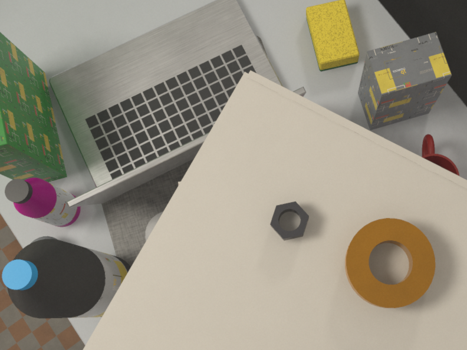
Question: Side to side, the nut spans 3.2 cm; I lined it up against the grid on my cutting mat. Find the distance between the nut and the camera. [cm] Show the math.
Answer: Physical span = 3.2 cm (your figure)
Opposite edges: (273, 215), (305, 226)
Span in the image = √((305 - 273)² + (226 - 215)²) = 34 px
Focal length ≈ 690 px
Distance from the camera = focal length · physical span / span in the image = 690 · 3.2 / 34 = 64.9 cm
